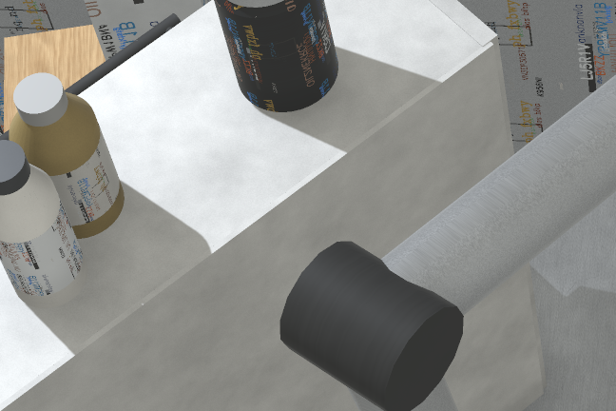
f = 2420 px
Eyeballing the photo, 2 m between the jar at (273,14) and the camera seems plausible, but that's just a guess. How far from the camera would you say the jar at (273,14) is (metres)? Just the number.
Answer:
1.4
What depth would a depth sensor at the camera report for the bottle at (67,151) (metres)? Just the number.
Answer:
1.4
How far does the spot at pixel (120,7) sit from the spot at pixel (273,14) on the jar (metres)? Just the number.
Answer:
0.6
